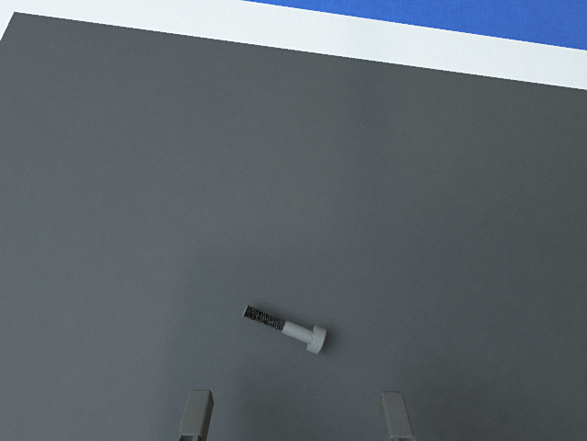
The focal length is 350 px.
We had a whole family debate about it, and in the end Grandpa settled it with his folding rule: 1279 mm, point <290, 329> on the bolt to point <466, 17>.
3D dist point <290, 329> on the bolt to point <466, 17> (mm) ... 1279
